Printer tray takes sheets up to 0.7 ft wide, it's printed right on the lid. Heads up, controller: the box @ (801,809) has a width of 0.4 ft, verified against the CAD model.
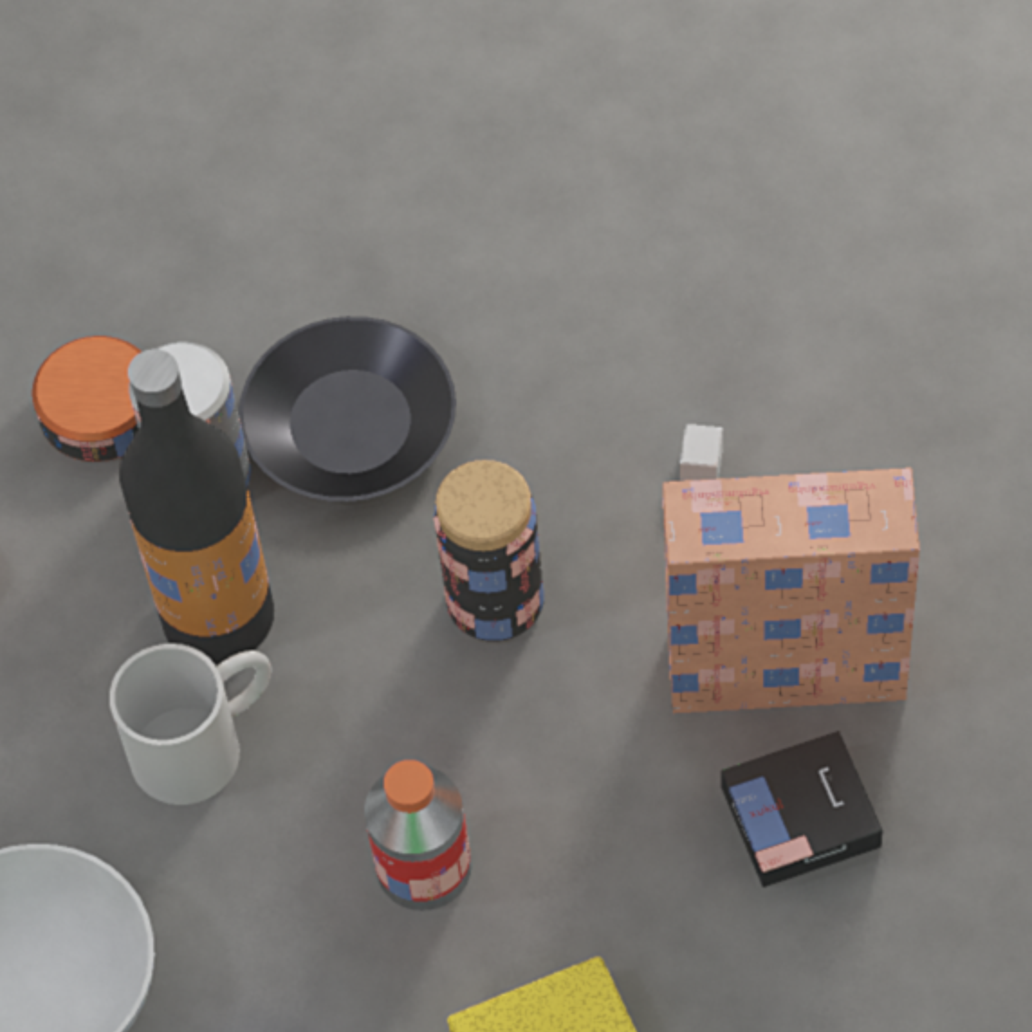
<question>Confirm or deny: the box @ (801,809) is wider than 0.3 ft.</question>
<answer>yes</answer>
